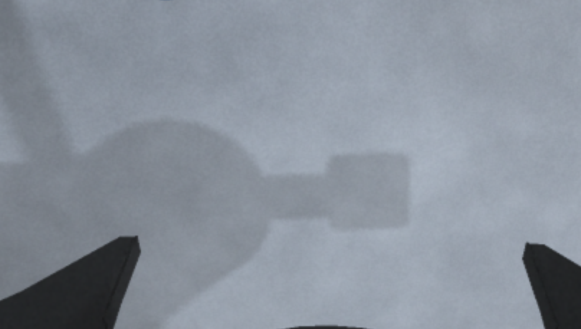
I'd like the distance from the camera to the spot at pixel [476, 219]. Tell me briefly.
Maybe 25 cm.
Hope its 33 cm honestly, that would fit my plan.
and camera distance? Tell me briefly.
The depth is 25 cm.
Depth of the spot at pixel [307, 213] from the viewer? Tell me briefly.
Approximately 24.2 cm.
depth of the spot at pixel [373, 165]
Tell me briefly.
23.6 cm.
